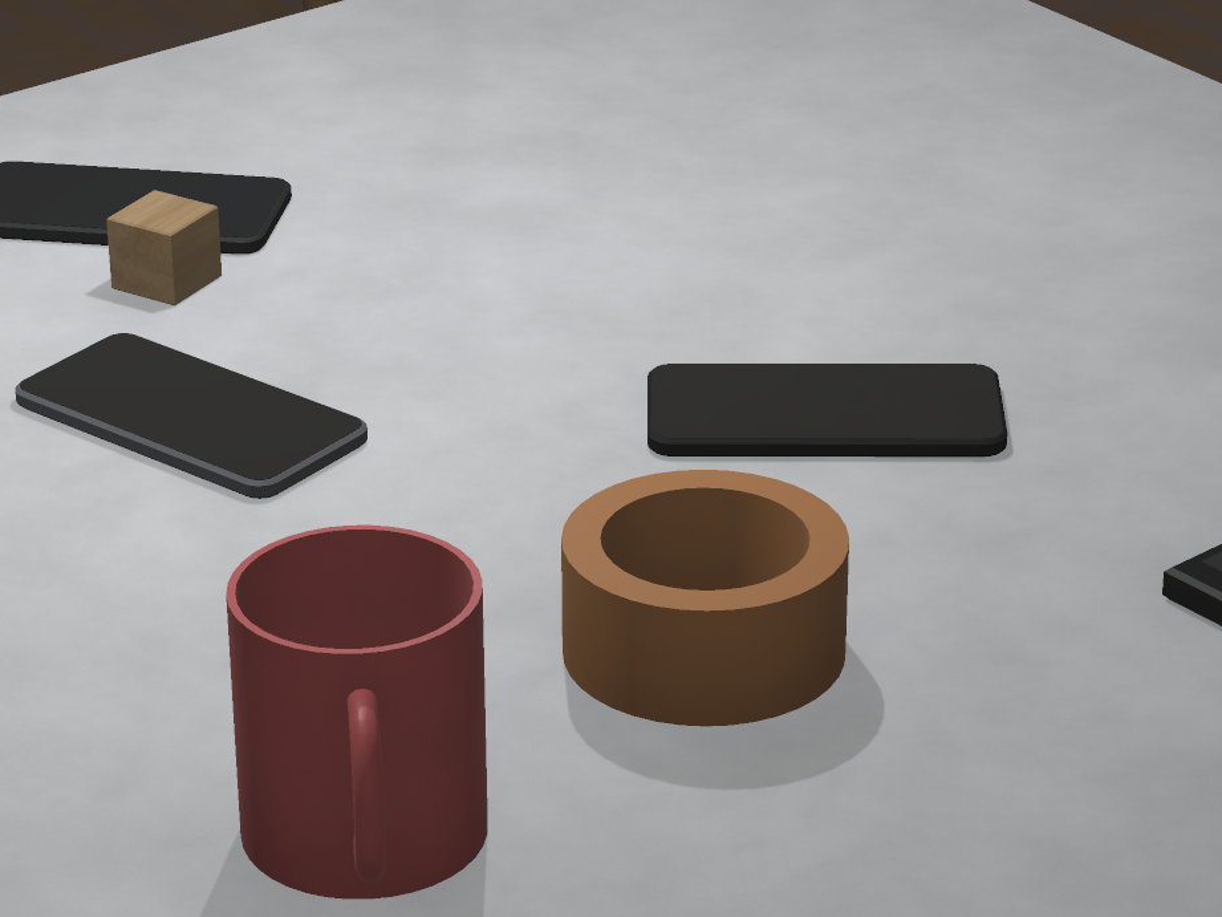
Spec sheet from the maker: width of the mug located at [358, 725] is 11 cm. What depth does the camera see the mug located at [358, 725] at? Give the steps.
Real size ≈ 11.0 cm (given)
Opposite edges: (234, 715), (485, 709)
Size in pixels = √((485 - 234)² + (715 - 709)²) = 251 px
Focal length ≈ 3910 px
Depth = focal length · real size / size in pixels = 3910 · 11.0 / 251 = 171.4 cm
